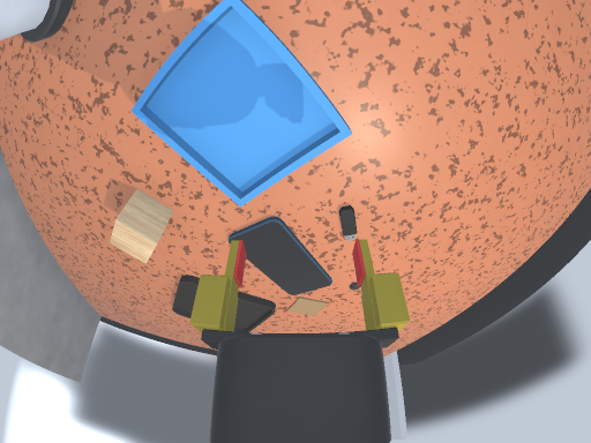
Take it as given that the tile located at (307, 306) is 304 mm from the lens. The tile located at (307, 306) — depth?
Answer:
304 mm
